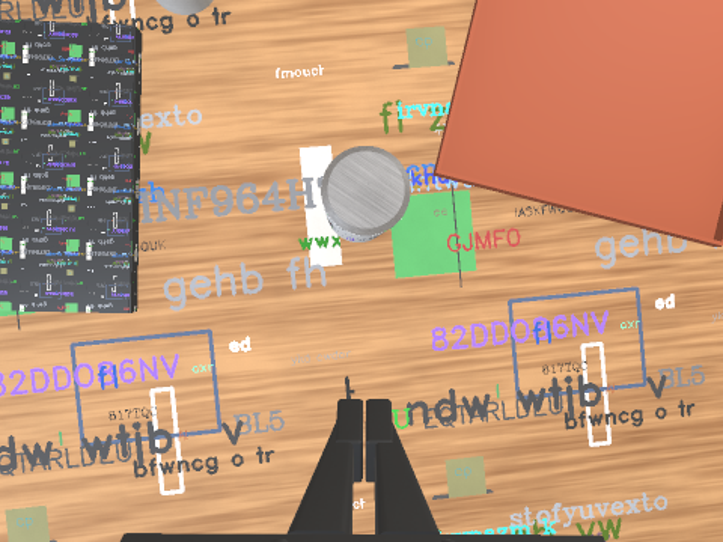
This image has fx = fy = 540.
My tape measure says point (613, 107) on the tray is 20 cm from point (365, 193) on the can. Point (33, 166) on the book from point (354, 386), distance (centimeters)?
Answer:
23
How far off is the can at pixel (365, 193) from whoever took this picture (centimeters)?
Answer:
23.6
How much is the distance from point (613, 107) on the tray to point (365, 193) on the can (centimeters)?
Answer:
20
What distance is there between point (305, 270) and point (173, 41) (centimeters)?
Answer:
16
